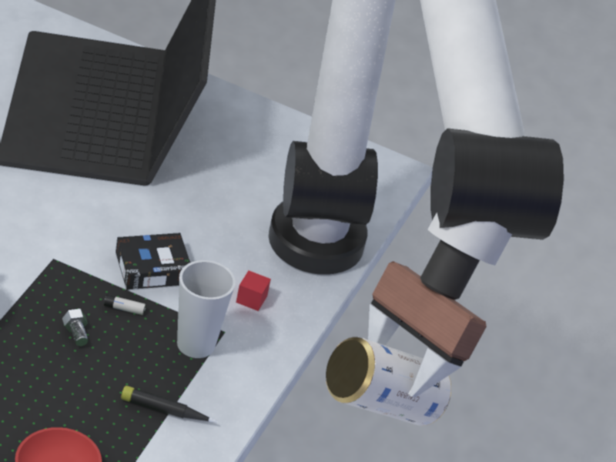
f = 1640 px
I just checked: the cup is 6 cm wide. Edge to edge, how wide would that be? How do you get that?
Physical span = 6.0 cm (as stated)
Answer: 6.0 cm
